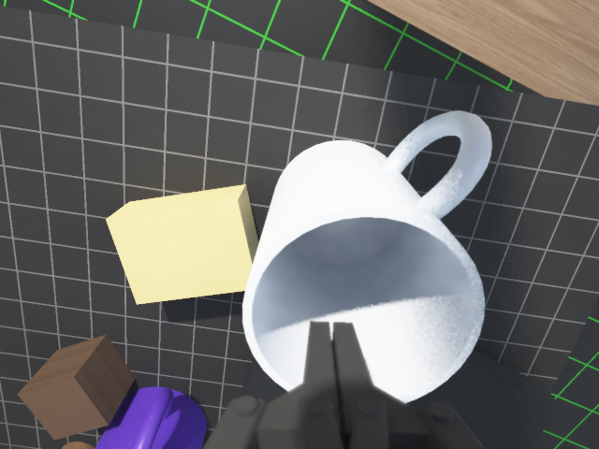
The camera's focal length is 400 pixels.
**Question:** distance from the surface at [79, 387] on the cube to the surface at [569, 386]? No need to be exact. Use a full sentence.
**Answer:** The direct distance between the surface at [79, 387] on the cube and the surface at [569, 386] works out to 33 cm.

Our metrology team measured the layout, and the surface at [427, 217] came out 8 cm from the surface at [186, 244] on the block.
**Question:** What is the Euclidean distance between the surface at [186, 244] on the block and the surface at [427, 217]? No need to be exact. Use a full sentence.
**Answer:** Going straight from the surface at [186, 244] on the block to the surface at [427, 217] covers 8 cm.

